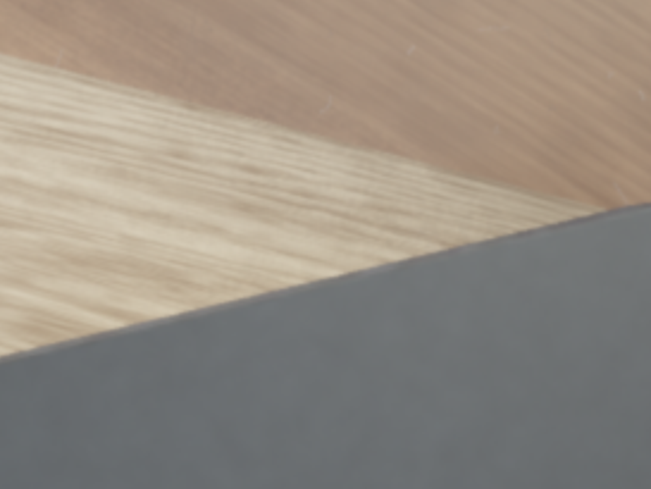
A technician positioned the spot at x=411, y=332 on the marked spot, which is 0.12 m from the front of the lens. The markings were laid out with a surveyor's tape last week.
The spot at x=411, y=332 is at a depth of 0.12 m.
